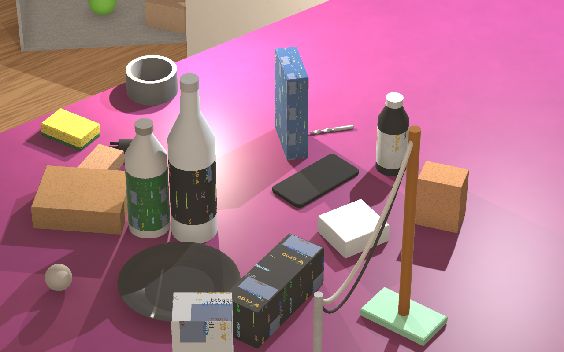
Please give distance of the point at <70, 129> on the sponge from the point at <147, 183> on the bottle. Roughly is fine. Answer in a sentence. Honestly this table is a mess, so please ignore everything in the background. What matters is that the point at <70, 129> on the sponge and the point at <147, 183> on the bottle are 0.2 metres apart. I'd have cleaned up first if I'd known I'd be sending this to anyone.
The stated value is 0.2 metres.
